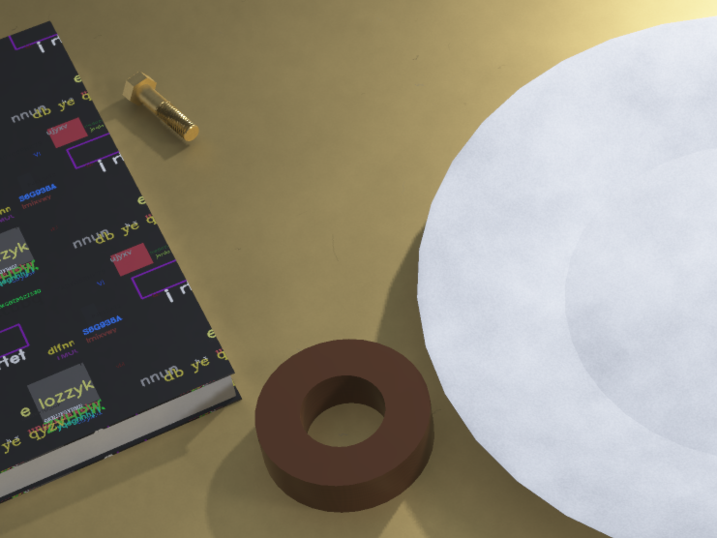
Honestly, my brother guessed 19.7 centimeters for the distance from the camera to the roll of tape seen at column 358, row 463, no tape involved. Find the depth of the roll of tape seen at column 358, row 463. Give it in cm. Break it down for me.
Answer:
Physical size ≈ 6.4 cm
Opposite edges: (261, 446), (430, 404)
Size in the image = √((430 − 261)² + (446 − 404)²) = 174 px
Focal length ≈ 2110 px
Depth = focal length × physical size / size in the image = 2110 × 6.4 / 174 = 77.6 cm
